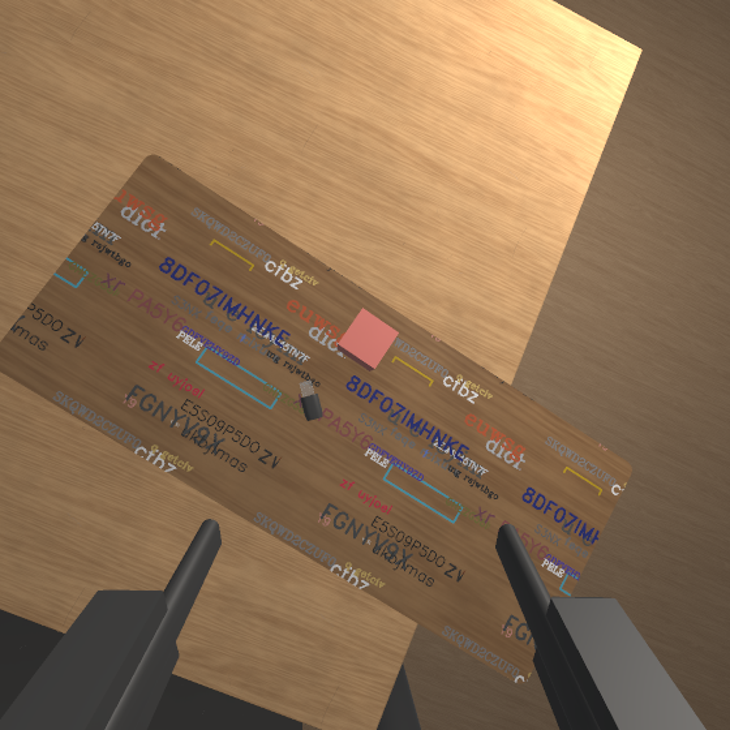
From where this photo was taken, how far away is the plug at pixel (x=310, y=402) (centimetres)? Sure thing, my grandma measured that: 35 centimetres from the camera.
35 centimetres.
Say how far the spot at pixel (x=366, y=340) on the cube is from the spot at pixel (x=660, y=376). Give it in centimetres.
127.3 centimetres.
